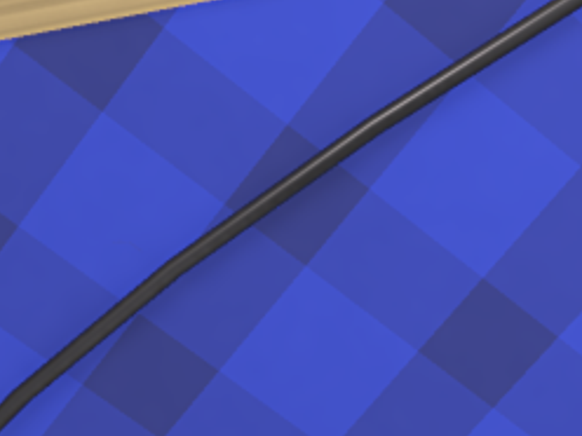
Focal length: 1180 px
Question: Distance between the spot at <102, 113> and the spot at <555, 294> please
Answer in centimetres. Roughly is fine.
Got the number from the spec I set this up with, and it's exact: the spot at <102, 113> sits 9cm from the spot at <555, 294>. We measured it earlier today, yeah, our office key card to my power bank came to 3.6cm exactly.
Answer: 9cm

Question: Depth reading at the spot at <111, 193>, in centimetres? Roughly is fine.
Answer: approximately 22cm

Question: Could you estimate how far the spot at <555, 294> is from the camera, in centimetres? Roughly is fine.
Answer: approximately 22cm

